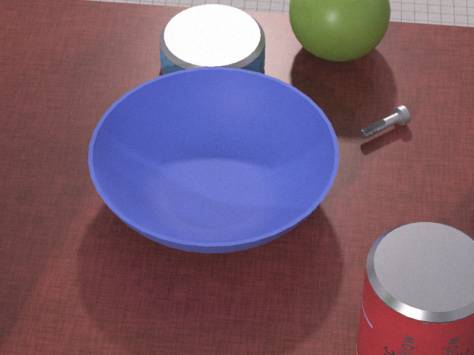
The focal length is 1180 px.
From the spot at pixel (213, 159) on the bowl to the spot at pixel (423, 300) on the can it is 267 millimeters.
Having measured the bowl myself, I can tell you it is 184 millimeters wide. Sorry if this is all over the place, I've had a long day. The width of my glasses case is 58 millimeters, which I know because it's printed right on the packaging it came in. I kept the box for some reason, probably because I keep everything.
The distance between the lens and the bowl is 929 millimeters.
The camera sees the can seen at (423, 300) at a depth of 692 millimeters.
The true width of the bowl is 184 millimeters.
